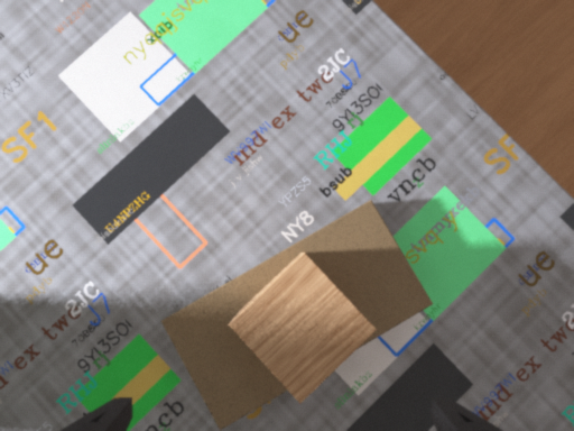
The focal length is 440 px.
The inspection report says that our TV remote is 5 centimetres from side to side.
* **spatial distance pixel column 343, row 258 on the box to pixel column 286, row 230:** 4.5 centimetres
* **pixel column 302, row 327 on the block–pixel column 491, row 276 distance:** 14.6 centimetres
